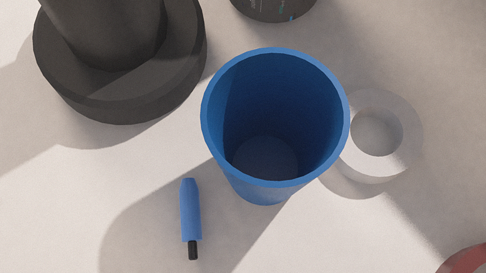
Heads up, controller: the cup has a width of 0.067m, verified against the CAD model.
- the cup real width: 0.067m
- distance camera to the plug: 0.297m
